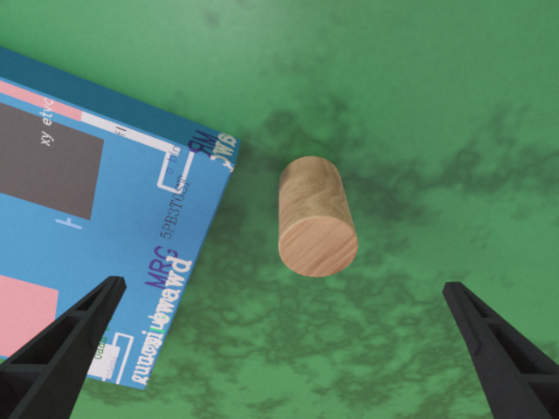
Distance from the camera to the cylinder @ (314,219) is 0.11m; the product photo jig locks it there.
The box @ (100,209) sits 0.132m from the camera.
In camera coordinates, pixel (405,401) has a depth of 0.241m.
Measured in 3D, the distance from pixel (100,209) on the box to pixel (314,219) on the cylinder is 0.077m.
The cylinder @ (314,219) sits 0.11m from the camera.
